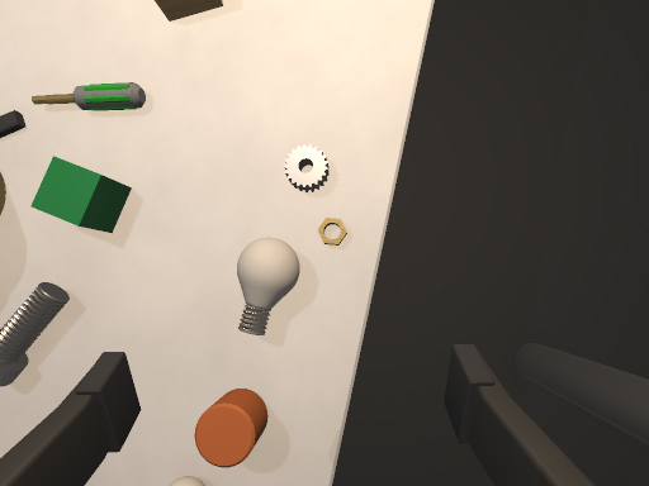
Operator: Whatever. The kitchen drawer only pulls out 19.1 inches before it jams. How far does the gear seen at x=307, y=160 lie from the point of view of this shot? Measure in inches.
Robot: The depth is 10 inches.
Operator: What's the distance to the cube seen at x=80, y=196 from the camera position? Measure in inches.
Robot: It's about 9.5 inches away.
